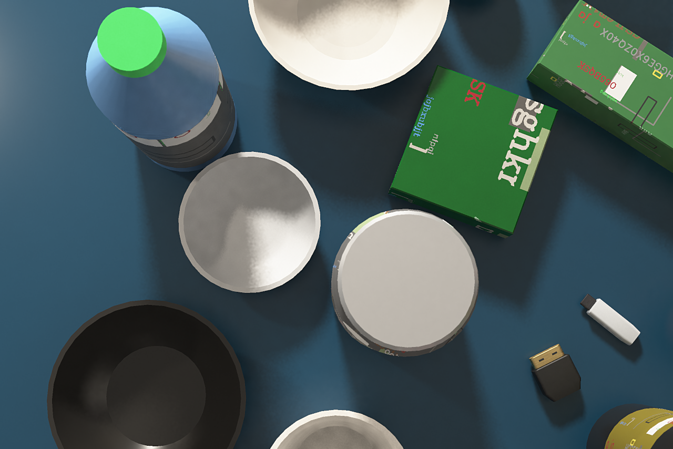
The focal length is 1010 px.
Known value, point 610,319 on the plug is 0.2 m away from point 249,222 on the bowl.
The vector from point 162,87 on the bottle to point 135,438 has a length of 0.205 m.
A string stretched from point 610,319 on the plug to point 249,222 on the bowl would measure 0.2 m.
